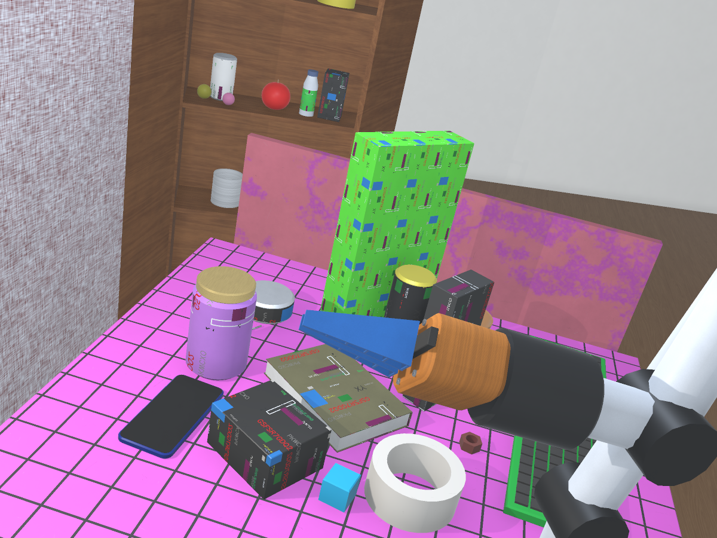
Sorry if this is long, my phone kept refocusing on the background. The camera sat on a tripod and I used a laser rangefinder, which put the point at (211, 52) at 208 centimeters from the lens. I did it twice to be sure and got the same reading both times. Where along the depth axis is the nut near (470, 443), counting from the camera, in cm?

94 centimeters.

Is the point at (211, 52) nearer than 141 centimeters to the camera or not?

No.

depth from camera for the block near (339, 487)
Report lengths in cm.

80 centimeters.

